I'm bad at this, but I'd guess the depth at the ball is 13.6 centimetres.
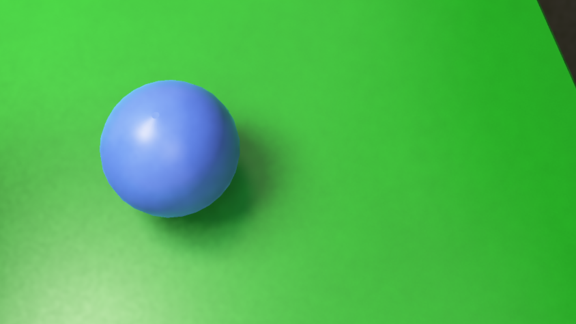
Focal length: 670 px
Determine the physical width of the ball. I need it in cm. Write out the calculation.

Distance from the camera: about 26.6 cm
Opposite edges: (104, 127), (235, 170)
Size in the image = sqrt((235 - 104)^2 + (170 - 127)^2) = 138 px
True size = distance from the camera * size in the image / focal length = 26.6 * 138 / 670 = 5.5 cm
